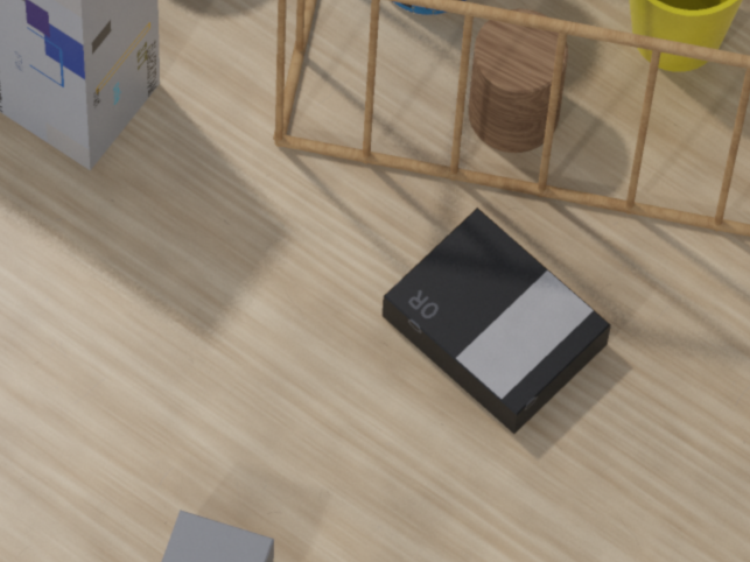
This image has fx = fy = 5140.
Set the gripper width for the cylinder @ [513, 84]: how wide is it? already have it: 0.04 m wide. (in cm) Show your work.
Physical span = 4.0 cm (from the question)
So the width is 4.0 cm.
